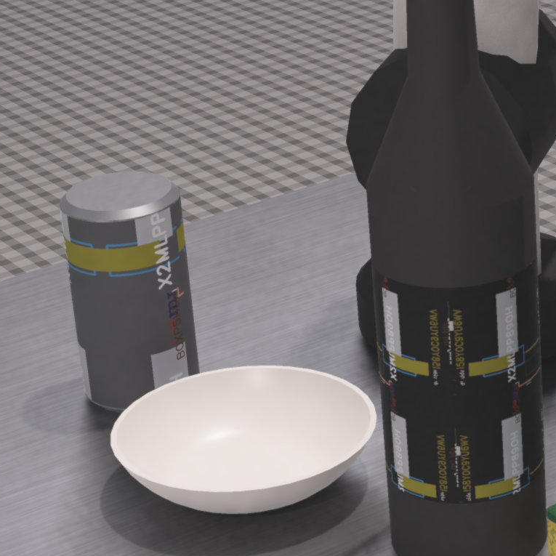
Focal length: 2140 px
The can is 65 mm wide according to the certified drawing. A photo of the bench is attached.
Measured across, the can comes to 65 mm.
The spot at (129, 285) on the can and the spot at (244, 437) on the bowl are 104 mm apart.
